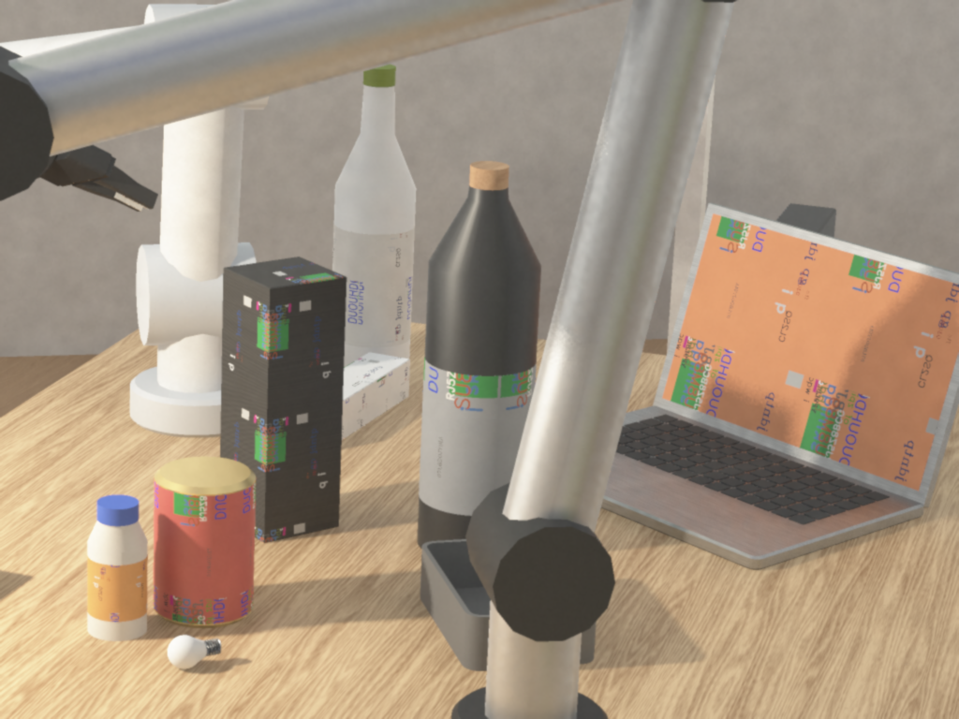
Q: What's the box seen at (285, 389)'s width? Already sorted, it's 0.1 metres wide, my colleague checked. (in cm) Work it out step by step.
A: Physical size: about 10.0 cm, as given
There's nothing to calculate: the width is 10.0 cm.
